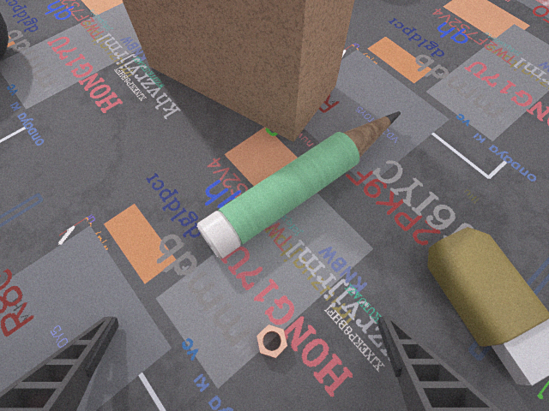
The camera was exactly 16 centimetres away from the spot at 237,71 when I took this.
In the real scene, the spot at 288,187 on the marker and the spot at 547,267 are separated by 12.1 centimetres, point to point.
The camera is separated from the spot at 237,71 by 16 centimetres.
